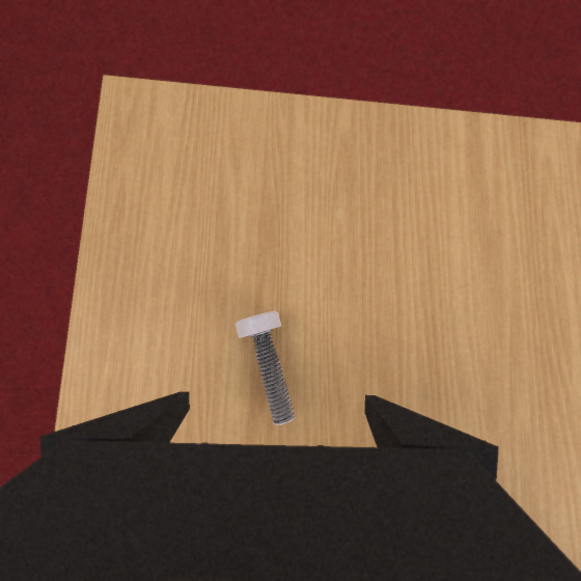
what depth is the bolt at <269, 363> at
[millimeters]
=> 187
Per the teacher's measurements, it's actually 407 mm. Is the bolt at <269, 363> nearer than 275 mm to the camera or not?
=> No
